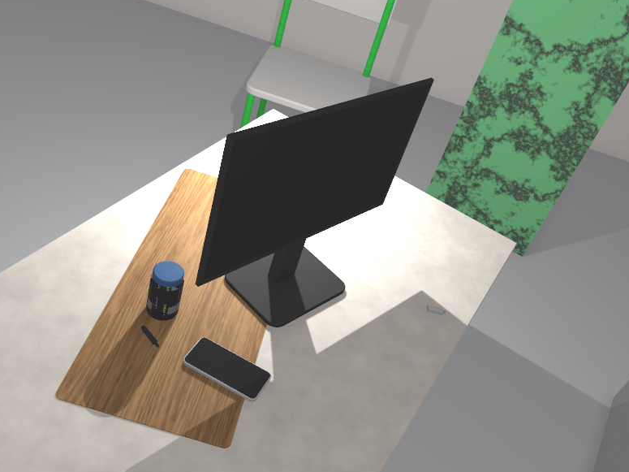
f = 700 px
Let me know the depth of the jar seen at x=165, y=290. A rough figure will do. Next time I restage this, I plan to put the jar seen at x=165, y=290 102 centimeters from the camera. 123 centimeters
